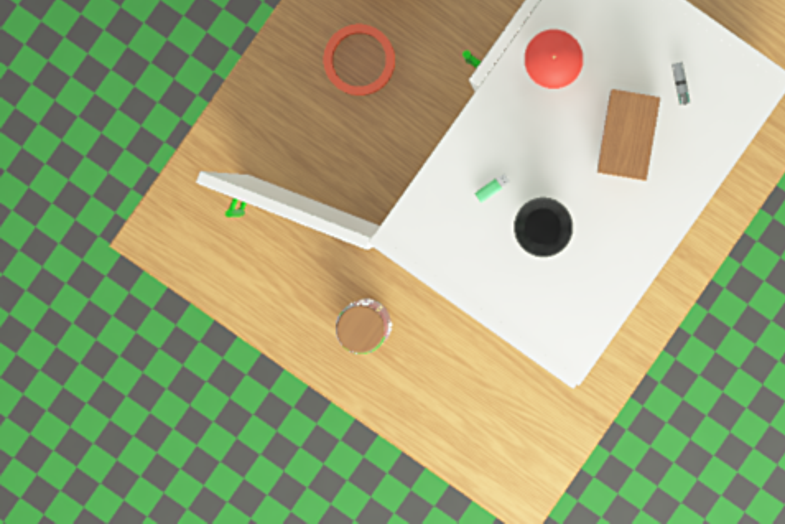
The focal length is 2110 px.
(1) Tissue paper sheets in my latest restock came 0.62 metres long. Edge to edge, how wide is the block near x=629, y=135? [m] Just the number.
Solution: 0.06
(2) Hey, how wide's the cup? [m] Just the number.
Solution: 0.07
